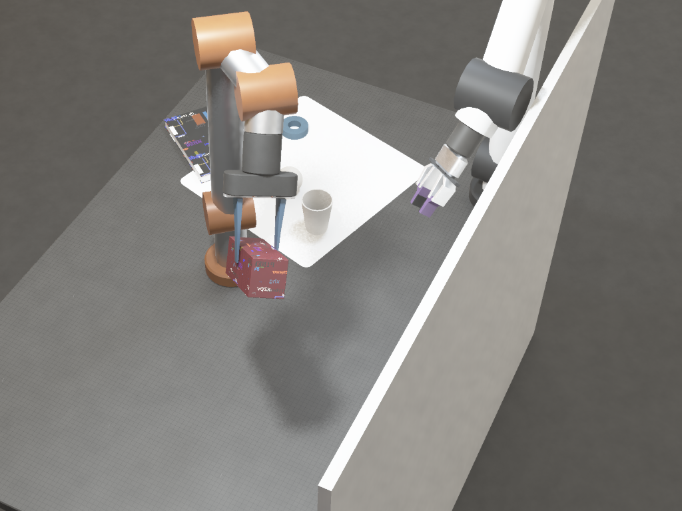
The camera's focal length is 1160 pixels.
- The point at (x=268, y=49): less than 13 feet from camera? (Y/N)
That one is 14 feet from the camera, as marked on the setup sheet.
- N
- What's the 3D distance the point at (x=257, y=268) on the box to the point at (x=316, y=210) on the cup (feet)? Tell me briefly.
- I get 2 feet.
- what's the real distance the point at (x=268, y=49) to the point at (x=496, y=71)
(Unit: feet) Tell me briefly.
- It comes to 7 feet.
